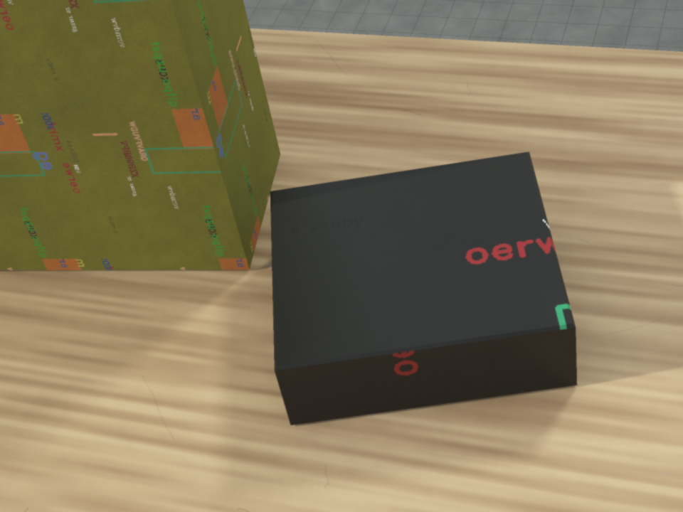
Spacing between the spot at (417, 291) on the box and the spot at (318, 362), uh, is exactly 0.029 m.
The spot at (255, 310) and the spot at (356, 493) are 0.064 m apart.
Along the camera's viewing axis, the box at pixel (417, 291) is 0.278 m out.
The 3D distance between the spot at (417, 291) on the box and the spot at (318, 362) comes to 0.029 m.
